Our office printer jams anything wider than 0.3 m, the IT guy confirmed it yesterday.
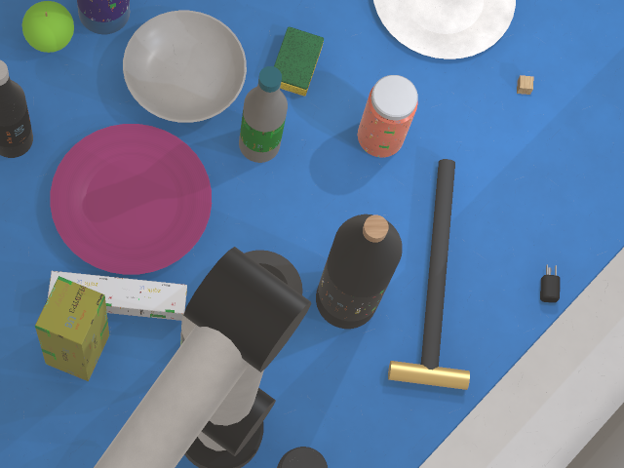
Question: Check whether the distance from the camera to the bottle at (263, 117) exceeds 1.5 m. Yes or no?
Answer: Yes.

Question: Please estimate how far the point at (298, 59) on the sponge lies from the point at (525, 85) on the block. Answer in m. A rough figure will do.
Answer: 0.3 m.

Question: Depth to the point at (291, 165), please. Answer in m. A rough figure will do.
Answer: 2.2 m.

